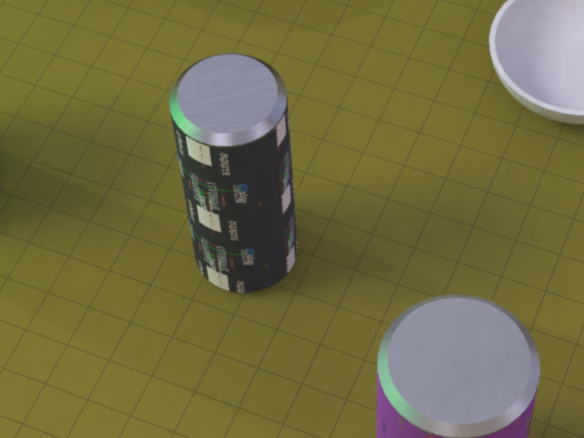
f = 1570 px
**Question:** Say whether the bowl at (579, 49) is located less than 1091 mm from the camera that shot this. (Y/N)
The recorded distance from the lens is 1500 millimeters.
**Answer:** N

